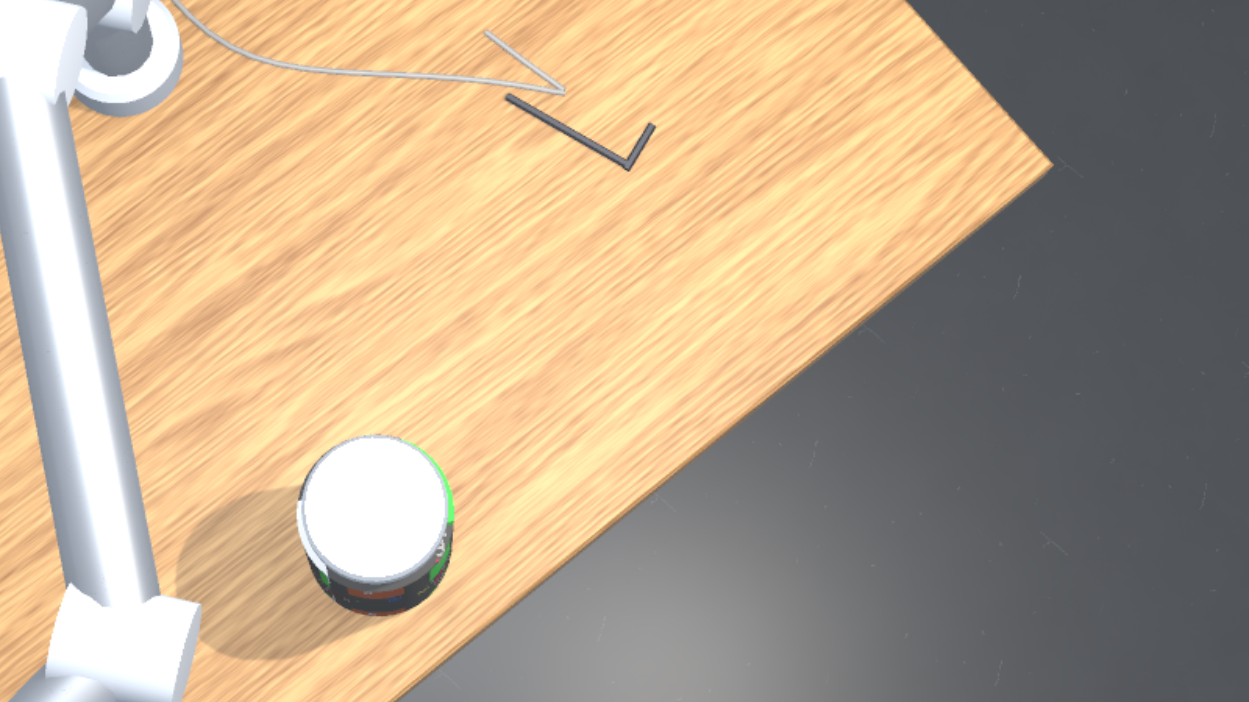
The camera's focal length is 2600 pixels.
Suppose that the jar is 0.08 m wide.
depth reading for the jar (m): 1.34
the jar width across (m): 0.08
